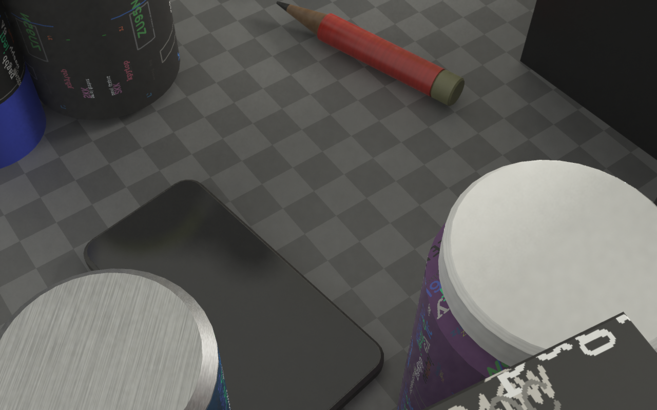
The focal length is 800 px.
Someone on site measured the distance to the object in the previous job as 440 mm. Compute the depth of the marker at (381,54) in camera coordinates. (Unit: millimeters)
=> 455 mm
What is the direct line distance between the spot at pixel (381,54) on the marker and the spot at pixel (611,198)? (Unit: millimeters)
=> 232 mm
